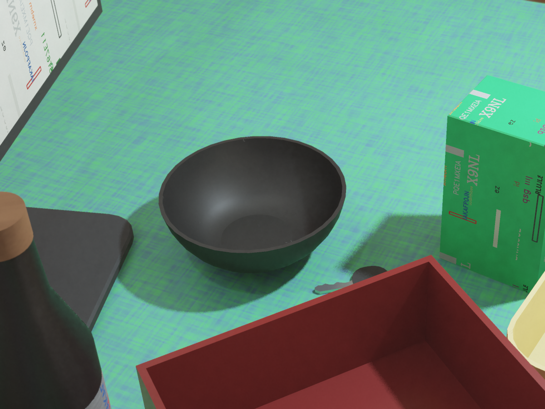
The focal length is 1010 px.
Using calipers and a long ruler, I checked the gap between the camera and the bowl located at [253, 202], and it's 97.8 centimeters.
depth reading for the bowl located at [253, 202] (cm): 97.8
